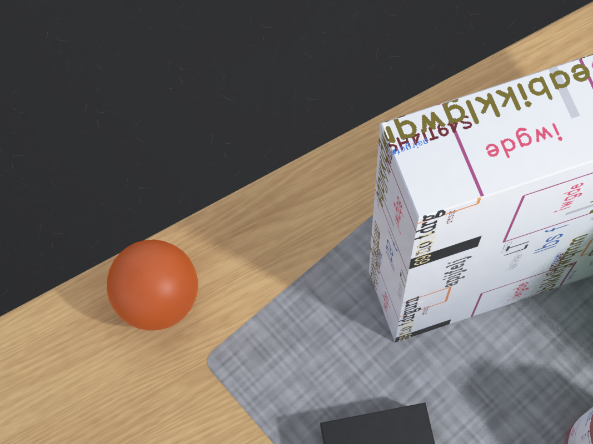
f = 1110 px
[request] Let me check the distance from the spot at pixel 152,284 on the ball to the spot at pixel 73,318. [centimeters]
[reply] about 9.7 cm
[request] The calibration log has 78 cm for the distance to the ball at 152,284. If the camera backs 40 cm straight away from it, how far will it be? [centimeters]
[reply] 118 cm
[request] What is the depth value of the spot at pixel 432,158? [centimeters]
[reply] about 57.8 cm
